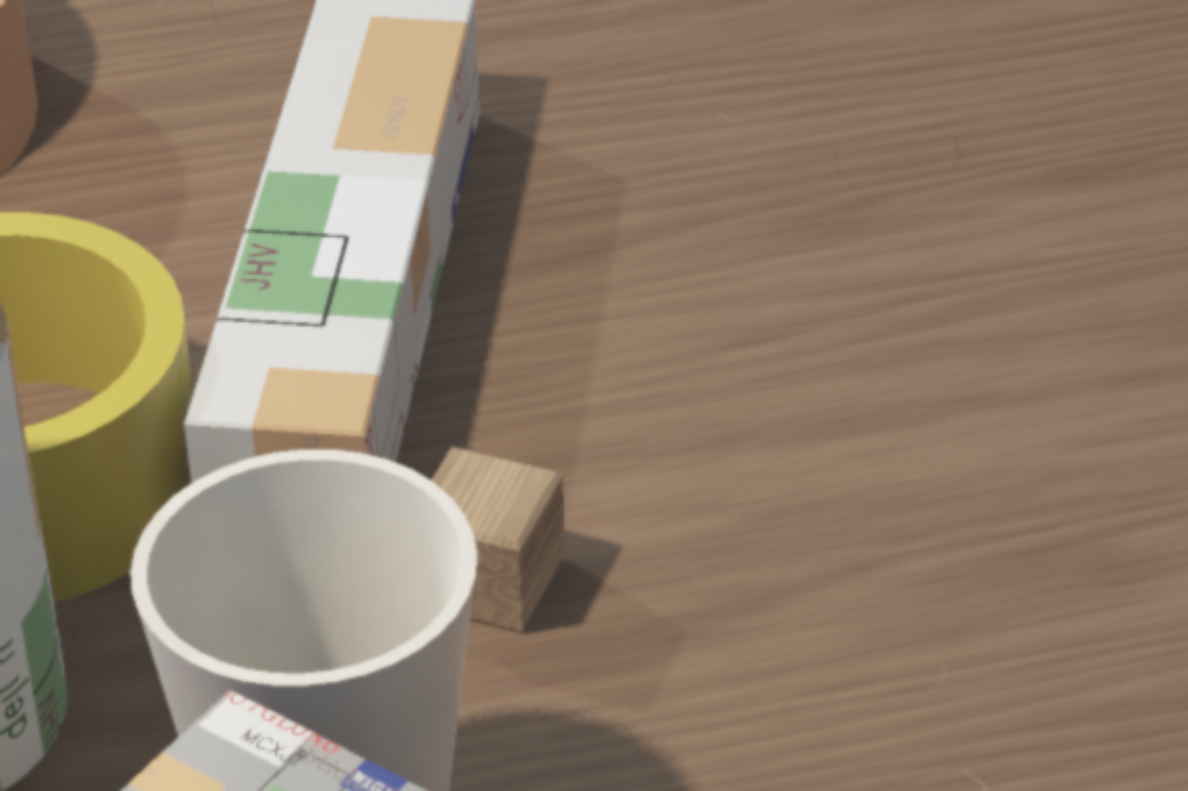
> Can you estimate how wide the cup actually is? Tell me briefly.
0.068 meters
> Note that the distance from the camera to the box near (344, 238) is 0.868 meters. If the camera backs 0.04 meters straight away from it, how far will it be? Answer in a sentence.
Going by the figure you gave, it's 0.908 meters.
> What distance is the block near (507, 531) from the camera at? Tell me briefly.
0.803 meters from the camera.
